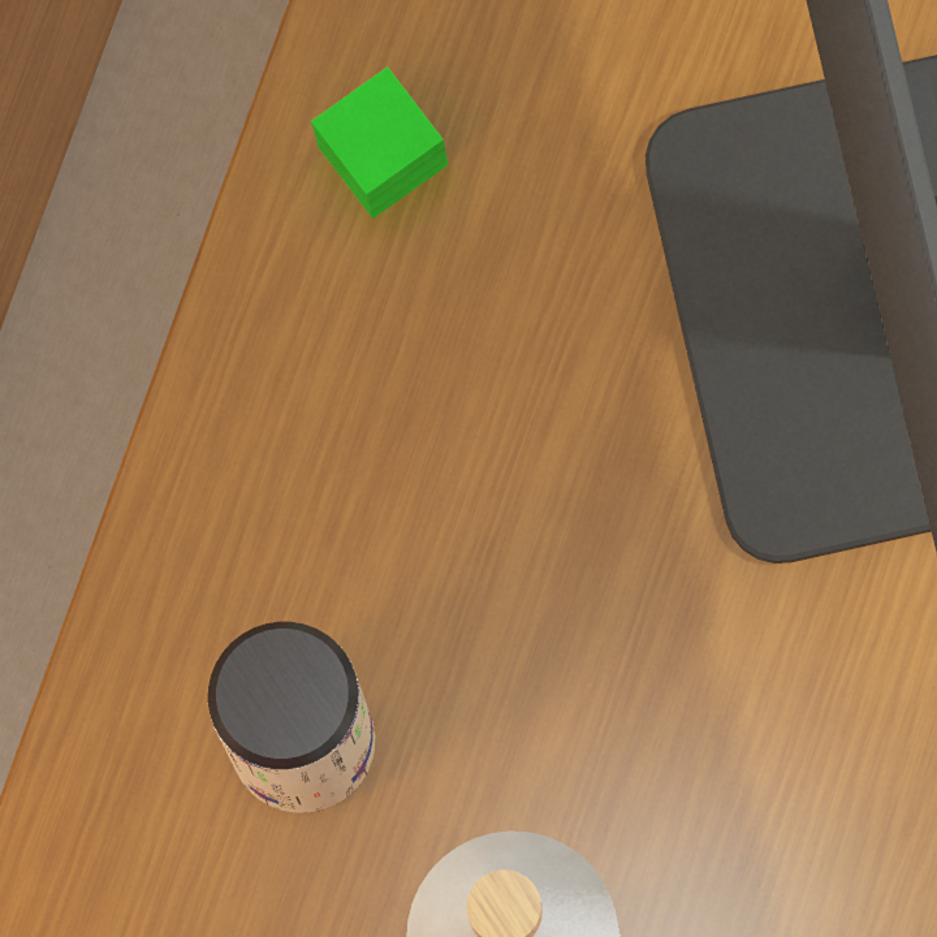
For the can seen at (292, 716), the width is 0.06 m.
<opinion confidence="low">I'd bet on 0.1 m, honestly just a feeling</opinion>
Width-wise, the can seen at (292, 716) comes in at 0.06 m.
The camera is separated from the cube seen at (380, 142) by 2.89 m.
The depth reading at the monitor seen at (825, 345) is 2.91 m.
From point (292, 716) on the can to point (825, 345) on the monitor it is 0.32 m.
